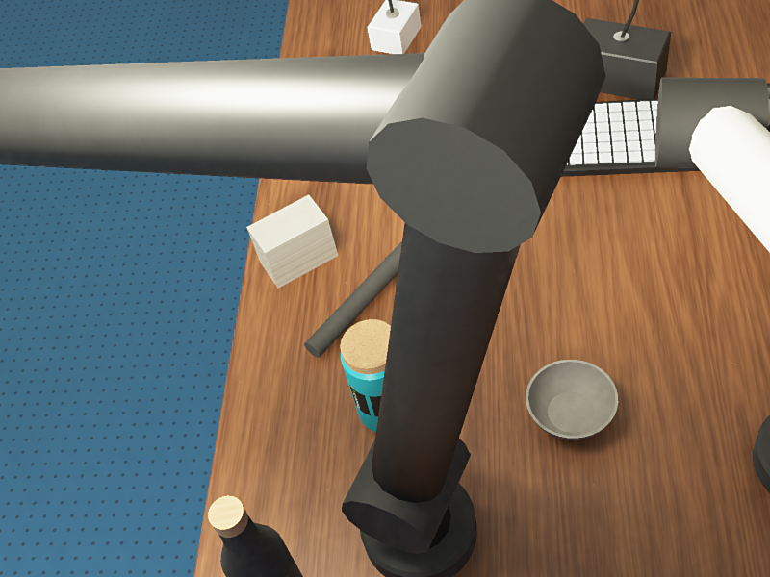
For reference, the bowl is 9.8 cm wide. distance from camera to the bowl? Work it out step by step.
Physical span ~ 9.8 cm (from the question)
Endpoints: (526, 400), (617, 400)
Span in pixels = 617 - 526 = 91 px
Focal length ~ 980 px
Depth = focal length * physical span / span in pixels = 980 * 9.8 / 91 = 105.5 cm
